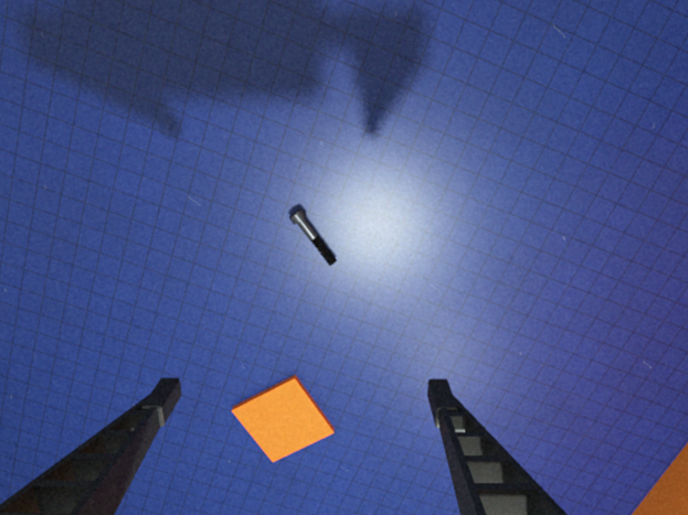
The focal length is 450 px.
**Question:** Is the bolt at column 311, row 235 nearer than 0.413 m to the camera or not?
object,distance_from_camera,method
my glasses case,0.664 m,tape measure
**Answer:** Yep.

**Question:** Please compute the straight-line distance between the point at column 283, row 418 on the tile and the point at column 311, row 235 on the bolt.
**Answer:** I get 0.173 m.

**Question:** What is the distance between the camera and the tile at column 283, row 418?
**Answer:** The camera is 0.403 m from the tile at column 283, row 418.

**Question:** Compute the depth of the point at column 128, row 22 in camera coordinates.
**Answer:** Approximately 0.306 m.

